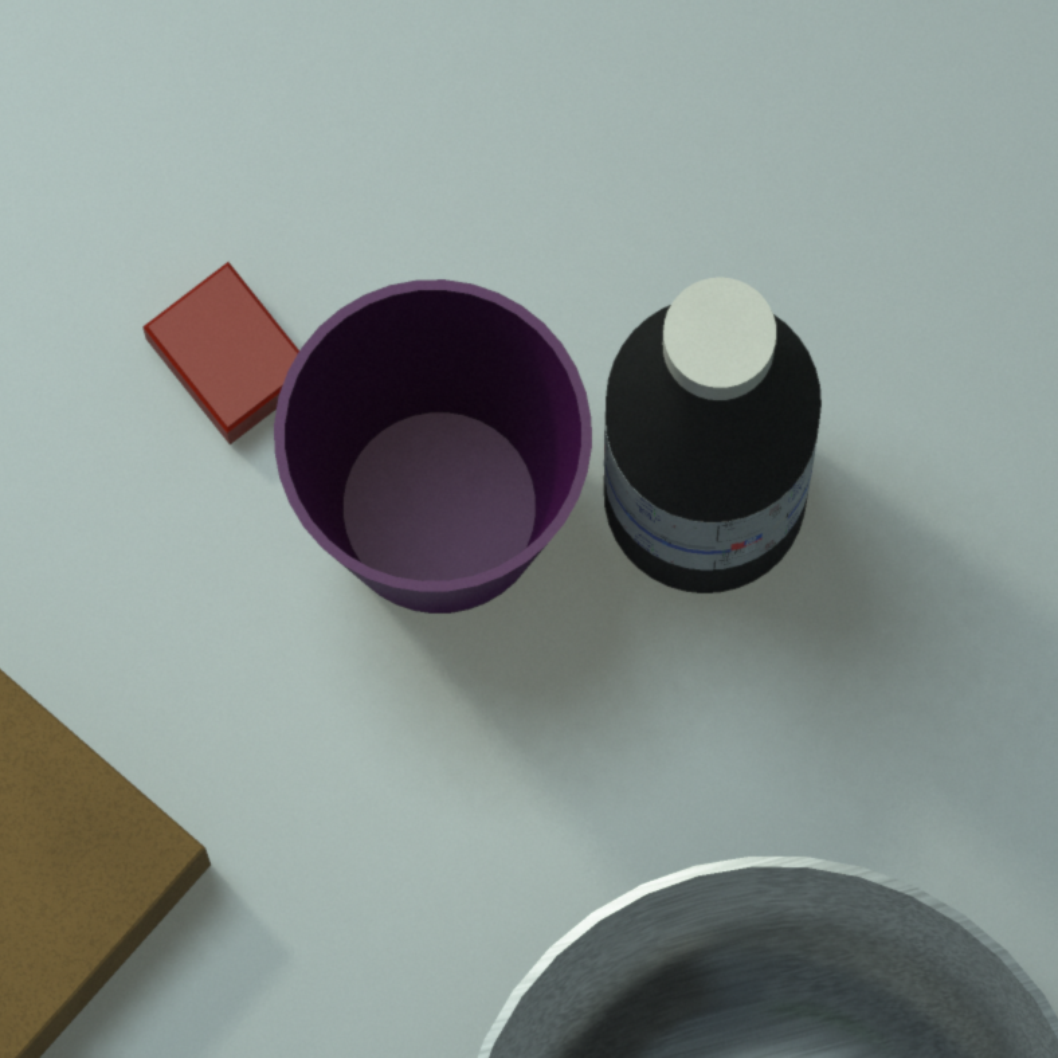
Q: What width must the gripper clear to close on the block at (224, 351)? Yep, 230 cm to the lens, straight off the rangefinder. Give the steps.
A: Distance ≈ 230.0 cm (your figure)
Endpoints: (183, 295), (274, 410)
Size in pixels = √((274 − 183)² + (410 − 295)²) = 147 px
Focal length ≈ 7850 px
Actual size = distance × size in pixels / focal length = 230.0 × 147 / 7850 = 4.3 cm
